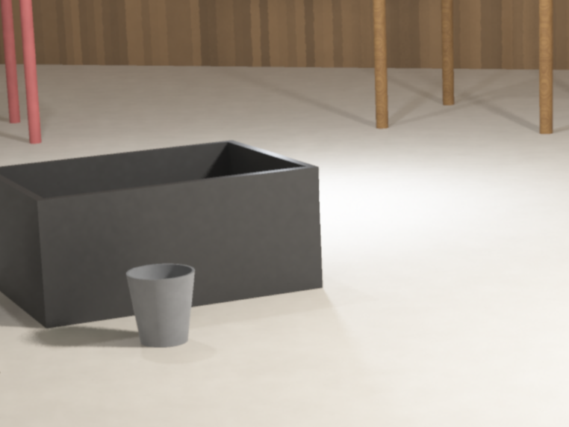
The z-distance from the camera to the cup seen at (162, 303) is 1.94 meters.
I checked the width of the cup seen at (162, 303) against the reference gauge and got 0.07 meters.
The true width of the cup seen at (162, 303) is 0.07 meters.
